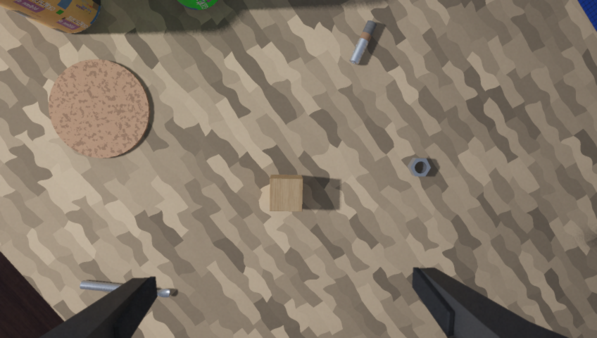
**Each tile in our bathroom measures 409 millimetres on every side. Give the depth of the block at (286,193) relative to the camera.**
357 millimetres

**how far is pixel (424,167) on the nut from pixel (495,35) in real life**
159 millimetres

